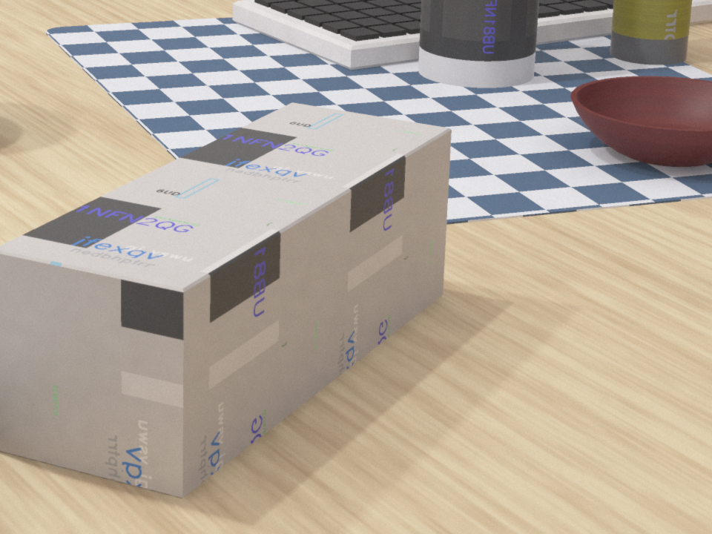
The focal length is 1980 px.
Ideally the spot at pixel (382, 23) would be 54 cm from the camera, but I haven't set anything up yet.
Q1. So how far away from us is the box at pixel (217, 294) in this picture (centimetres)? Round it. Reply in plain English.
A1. About 61 cm.

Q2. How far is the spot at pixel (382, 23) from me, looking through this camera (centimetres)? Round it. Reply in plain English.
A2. The camera is 115 cm from the spot at pixel (382, 23).

